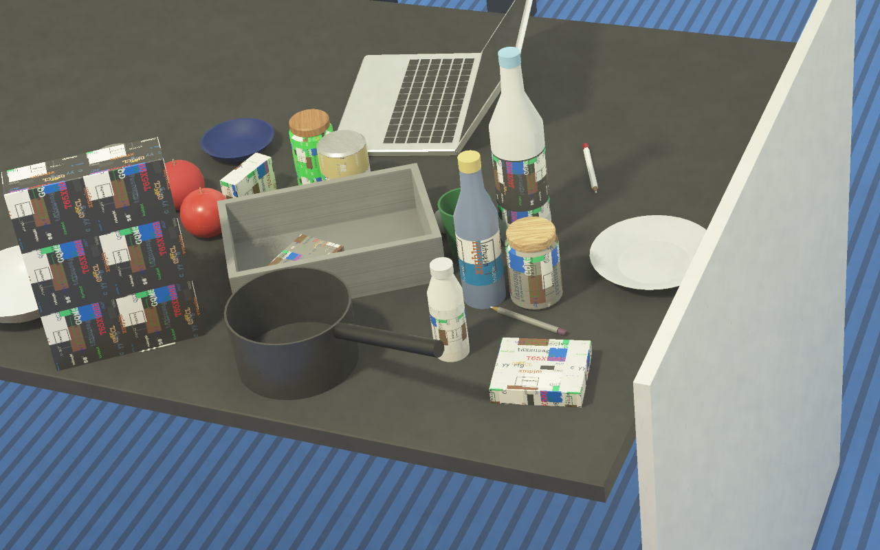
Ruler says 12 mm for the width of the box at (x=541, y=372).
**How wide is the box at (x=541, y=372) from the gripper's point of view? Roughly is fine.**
I think there's been a mix-up: it looks like 12 centimeters, not 12 mm.

